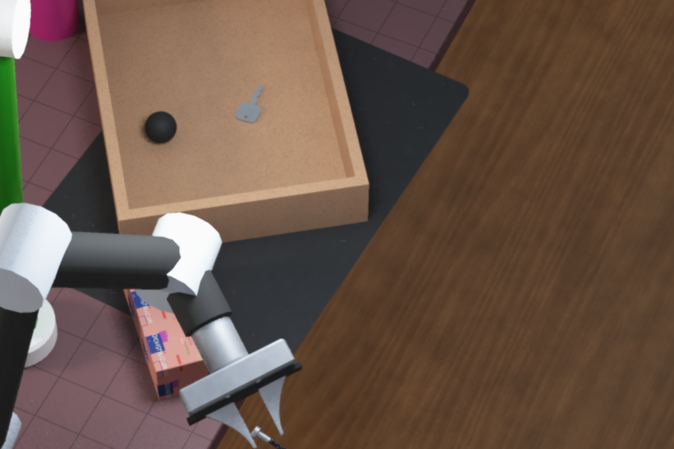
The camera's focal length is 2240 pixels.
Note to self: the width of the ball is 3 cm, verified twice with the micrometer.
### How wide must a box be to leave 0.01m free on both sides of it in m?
Going by the figure you gave, it's 0.05m.

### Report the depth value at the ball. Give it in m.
It's 2.16m away.

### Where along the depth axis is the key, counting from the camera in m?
2.2m.

